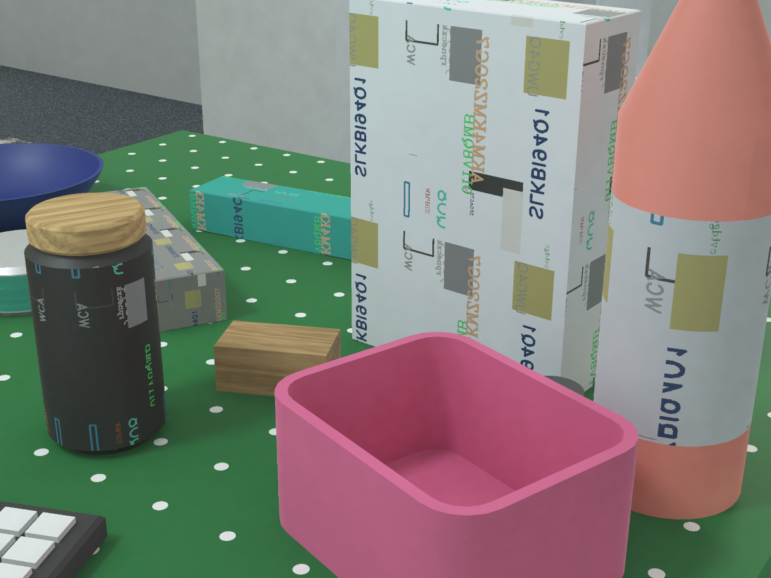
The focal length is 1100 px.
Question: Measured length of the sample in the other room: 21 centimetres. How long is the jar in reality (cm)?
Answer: approximately 14 centimetres

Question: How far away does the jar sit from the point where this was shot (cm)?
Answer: approximately 54 centimetres

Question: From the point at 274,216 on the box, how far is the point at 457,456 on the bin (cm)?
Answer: approximately 35 centimetres

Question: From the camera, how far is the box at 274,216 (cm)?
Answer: approximately 86 centimetres

